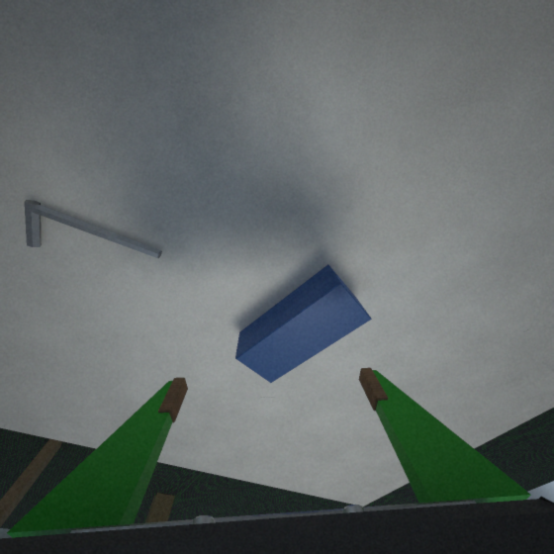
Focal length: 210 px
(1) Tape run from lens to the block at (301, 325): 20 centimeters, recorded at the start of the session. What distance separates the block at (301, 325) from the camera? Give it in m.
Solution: 0.2 m
